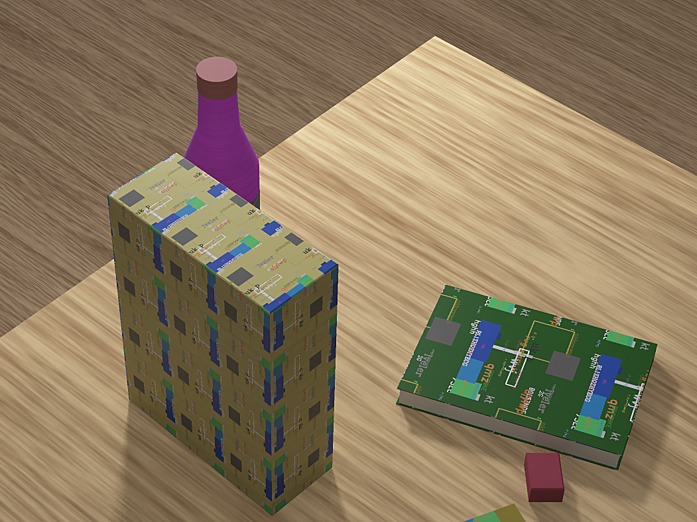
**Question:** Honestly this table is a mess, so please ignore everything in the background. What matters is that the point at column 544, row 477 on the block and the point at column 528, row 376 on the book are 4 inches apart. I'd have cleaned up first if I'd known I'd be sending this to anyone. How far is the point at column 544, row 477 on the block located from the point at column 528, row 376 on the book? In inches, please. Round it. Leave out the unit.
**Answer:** 4

